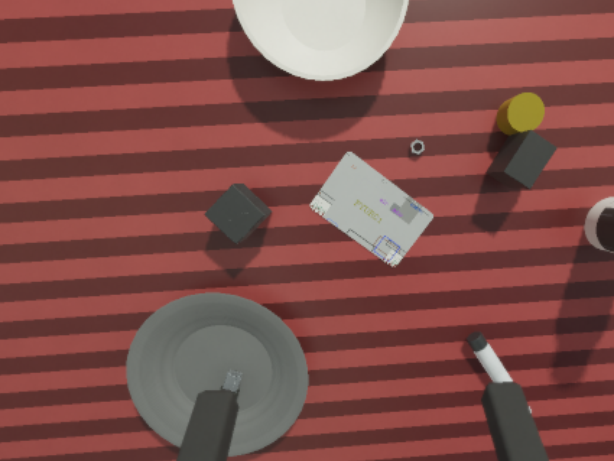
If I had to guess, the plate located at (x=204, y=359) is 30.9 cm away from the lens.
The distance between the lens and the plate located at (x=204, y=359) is 33.2 cm.
